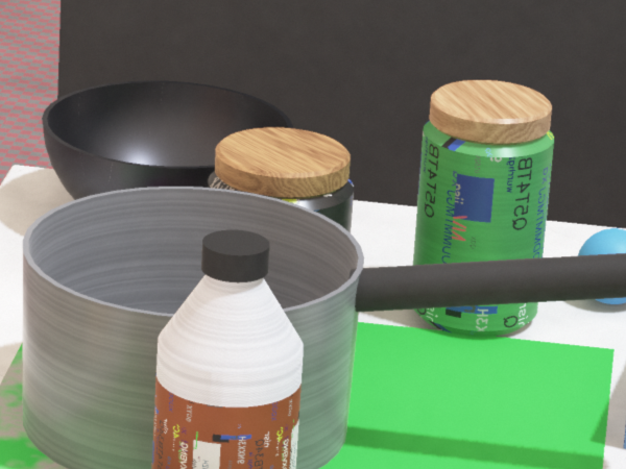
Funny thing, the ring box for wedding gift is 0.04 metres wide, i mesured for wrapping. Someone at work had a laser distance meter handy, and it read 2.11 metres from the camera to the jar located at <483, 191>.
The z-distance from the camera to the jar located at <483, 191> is 2.11 metres.
